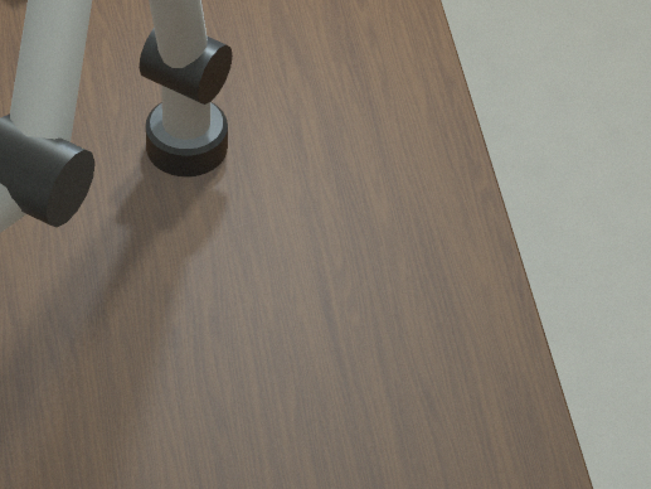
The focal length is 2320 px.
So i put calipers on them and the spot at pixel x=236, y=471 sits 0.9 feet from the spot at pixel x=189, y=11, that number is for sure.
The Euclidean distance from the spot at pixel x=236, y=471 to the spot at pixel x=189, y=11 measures 0.9 feet.
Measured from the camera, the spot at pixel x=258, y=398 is 4.5 feet away.
